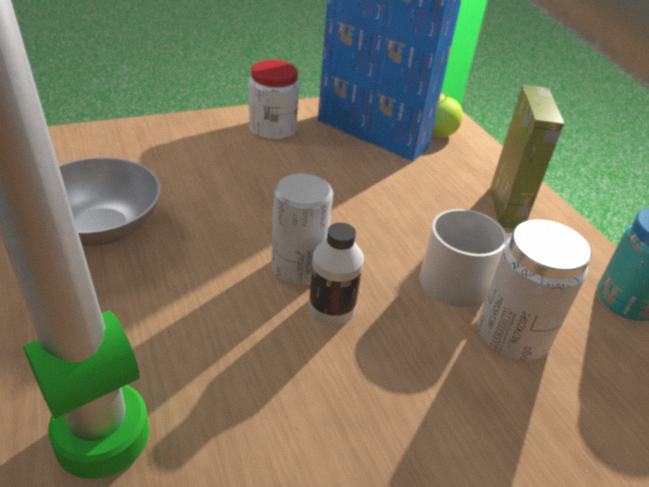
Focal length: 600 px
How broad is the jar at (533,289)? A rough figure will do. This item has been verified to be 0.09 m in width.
0.09 m.
